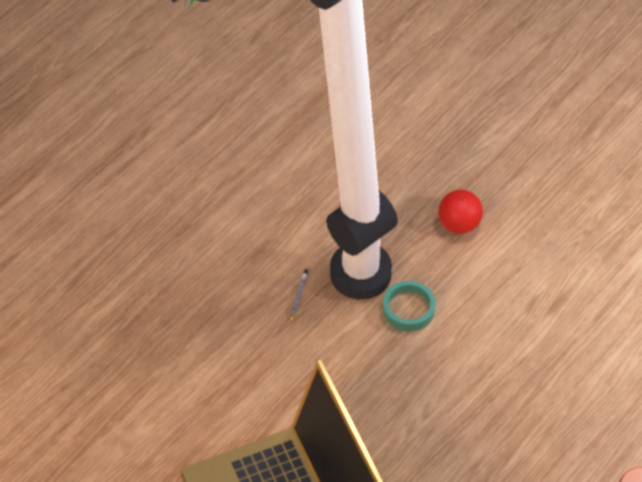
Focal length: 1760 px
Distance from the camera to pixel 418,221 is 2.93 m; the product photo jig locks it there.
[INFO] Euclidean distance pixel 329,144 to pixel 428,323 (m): 0.4
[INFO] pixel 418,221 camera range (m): 2.93
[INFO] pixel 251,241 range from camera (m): 2.91
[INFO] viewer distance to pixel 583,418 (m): 2.71
